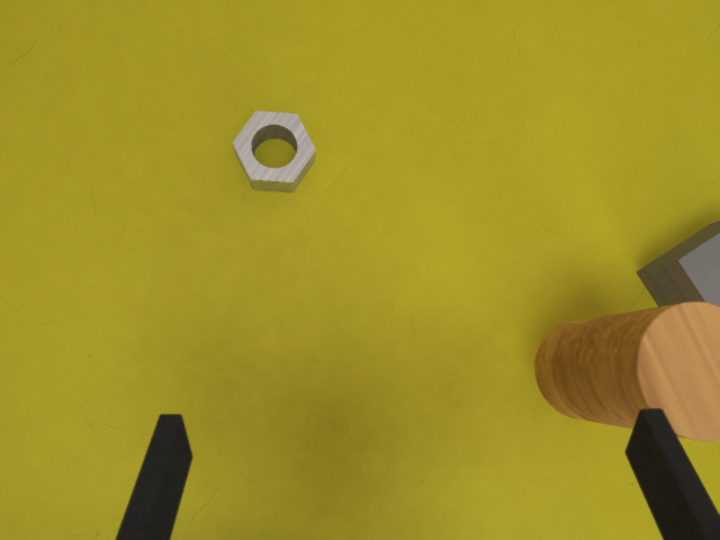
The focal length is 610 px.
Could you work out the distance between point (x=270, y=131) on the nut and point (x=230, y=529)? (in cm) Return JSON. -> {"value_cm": 17.6}
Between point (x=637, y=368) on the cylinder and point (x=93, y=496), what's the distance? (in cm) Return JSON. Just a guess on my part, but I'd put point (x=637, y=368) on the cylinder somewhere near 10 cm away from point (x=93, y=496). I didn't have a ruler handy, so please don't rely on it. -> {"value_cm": 21.9}
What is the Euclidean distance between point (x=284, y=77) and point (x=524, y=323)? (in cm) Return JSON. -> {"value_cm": 16.5}
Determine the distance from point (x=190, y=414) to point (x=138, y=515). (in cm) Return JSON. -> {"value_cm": 14.8}
